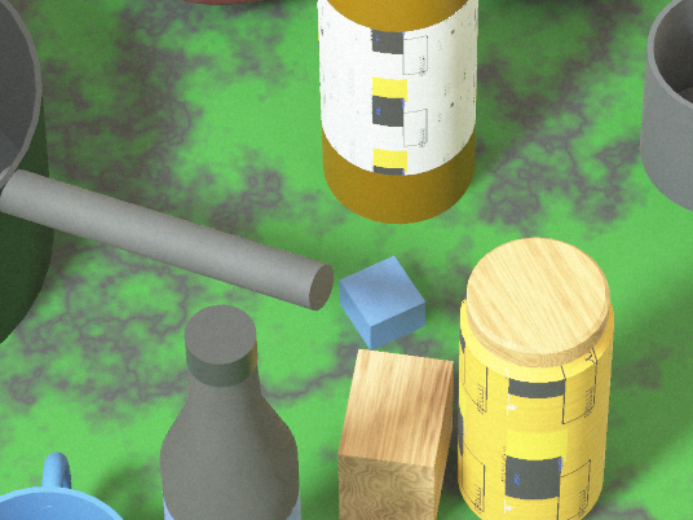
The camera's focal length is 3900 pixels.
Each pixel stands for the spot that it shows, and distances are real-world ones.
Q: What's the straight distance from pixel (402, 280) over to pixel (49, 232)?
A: 0.18 m
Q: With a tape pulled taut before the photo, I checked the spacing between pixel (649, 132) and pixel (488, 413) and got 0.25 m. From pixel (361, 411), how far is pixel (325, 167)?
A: 0.2 m
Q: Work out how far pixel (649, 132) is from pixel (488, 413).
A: 0.25 m
